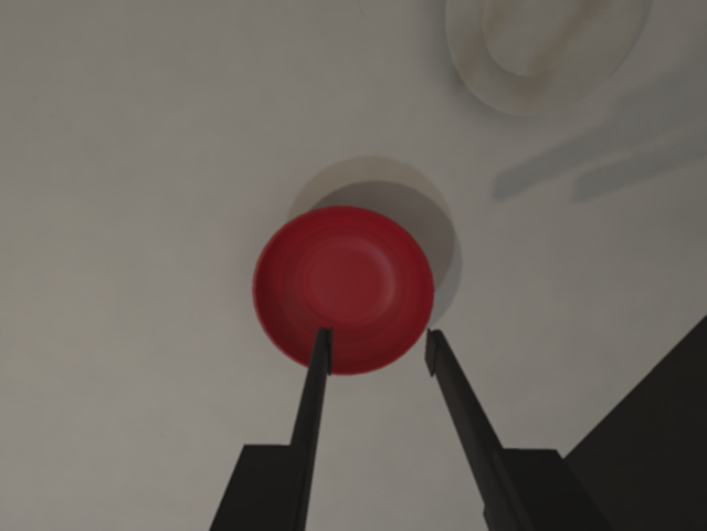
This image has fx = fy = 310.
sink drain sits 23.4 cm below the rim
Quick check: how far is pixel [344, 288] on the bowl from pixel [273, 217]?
around 9.7 cm
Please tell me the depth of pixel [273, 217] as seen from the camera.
around 30 cm
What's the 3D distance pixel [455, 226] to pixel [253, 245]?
around 19.7 cm
